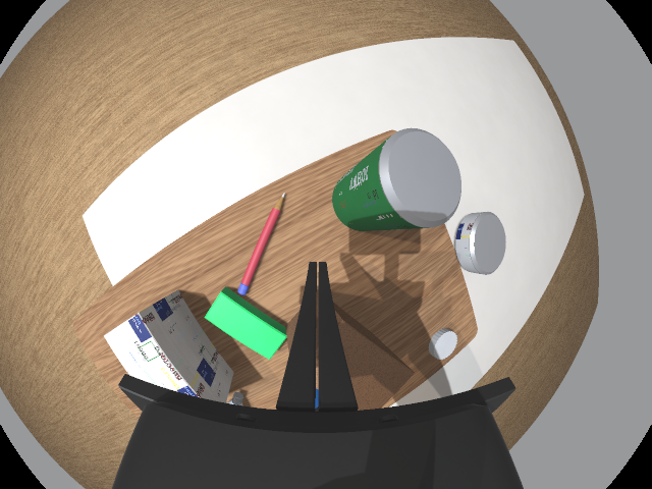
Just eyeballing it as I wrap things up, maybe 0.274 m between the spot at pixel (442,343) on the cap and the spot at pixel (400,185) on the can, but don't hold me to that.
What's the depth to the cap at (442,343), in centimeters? About 26.7 centimeters.
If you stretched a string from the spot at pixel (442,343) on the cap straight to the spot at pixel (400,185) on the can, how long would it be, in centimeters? About 24.9 centimeters.
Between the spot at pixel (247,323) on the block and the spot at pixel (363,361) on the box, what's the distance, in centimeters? About 11.3 centimeters.
